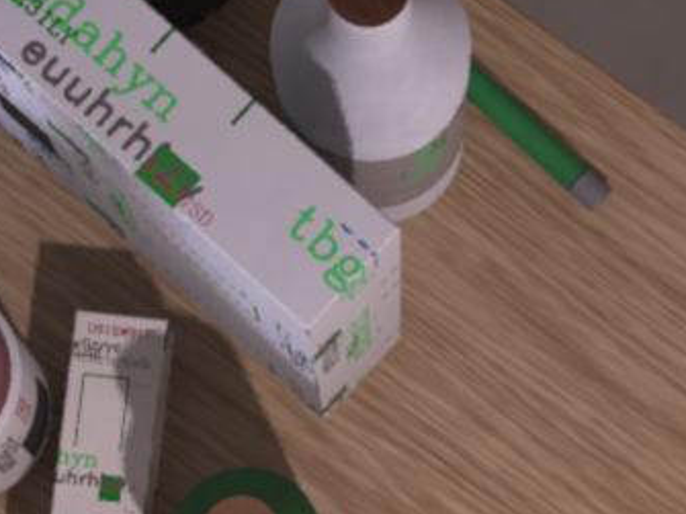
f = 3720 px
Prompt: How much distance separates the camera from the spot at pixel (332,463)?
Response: Roughly 1.57 m

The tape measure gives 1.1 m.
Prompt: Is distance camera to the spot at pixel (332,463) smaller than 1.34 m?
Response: Yes

